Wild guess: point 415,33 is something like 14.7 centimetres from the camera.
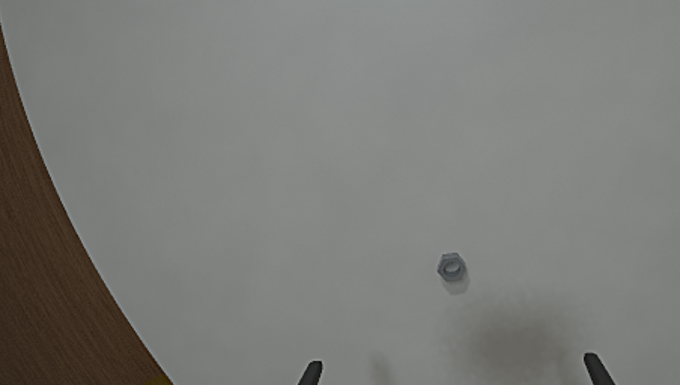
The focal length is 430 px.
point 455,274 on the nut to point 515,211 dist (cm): 4.5
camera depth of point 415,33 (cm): 19.3
